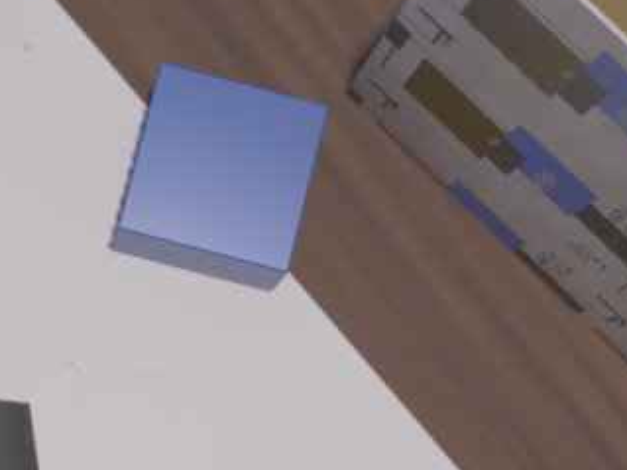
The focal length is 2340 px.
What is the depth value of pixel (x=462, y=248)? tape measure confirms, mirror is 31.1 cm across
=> 56 cm.
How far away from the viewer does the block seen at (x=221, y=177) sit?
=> 51.5 cm.
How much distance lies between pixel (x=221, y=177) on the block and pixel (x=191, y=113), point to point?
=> 1.6 cm.
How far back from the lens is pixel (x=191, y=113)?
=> 51.7 cm.
